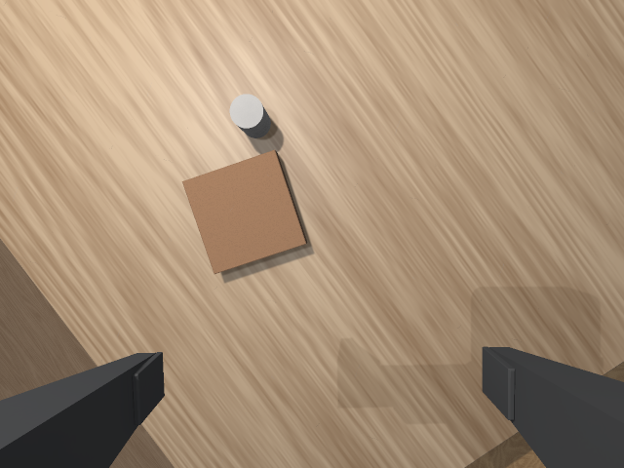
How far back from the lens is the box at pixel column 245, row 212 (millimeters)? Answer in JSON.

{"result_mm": 423}

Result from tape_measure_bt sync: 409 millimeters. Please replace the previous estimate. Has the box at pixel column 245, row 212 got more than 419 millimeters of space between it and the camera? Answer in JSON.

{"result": false}

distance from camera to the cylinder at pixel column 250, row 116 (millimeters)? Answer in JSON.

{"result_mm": 377}

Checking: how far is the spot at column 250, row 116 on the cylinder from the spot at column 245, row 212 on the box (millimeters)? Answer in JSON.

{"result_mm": 95}

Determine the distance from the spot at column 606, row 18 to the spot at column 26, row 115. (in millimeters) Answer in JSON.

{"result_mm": 626}

